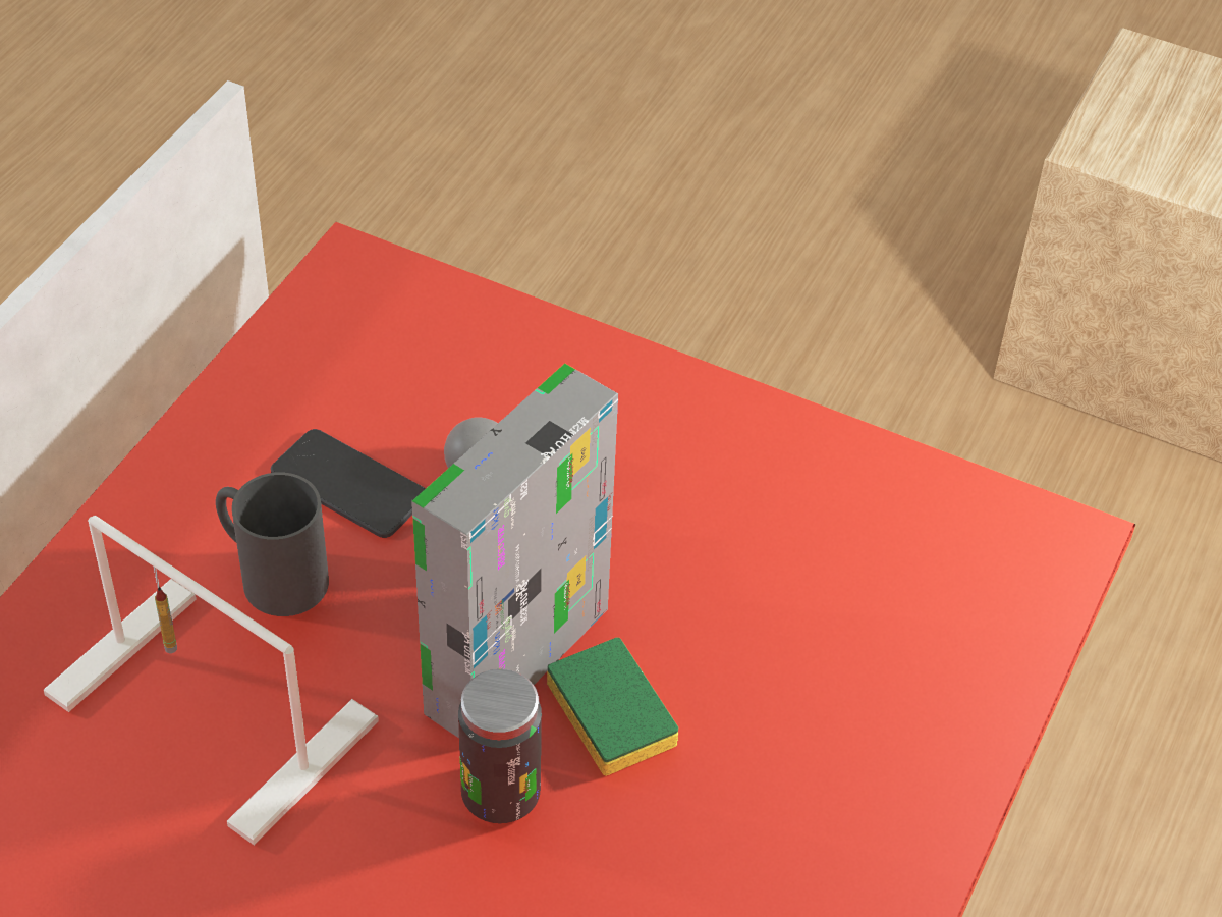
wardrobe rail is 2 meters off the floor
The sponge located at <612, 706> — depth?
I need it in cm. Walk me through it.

Physical size ~ 7.9 cm
Endpoints: (574, 728), (649, 682)
Size in the image = sqrt((649 - 574)**2 + (728 - 682)**2) = 88 px
Focal length ~ 2160 px
Depth = focal length * physical size / size in the image = 2160 * 7.9 / 88 = 193.9 cm
